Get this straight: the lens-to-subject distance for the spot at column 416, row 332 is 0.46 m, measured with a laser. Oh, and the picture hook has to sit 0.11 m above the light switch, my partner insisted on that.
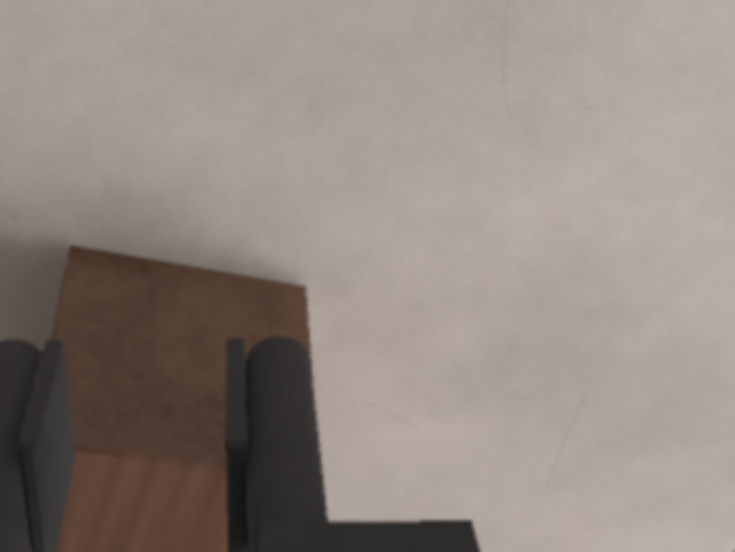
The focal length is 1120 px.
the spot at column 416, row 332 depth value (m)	0.46
